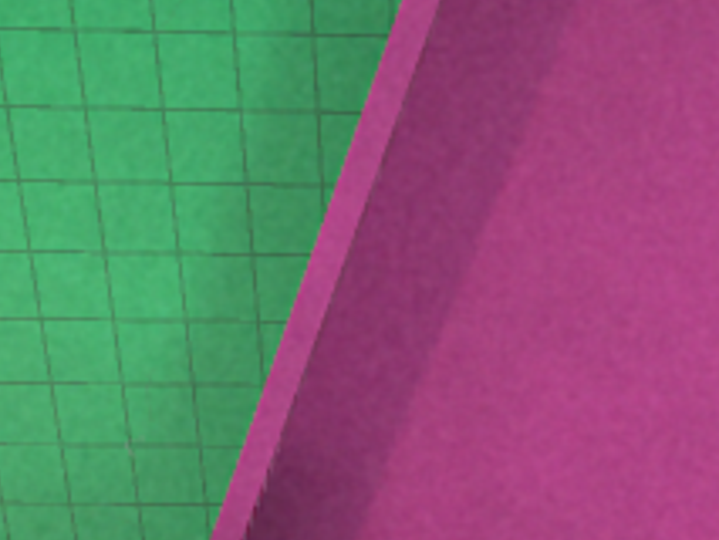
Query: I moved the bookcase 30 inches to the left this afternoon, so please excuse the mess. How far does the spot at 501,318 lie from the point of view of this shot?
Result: roughly 7.9 inches
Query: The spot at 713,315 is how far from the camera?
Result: roughly 7.7 inches
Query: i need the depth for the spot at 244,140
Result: roughly 7.8 inches
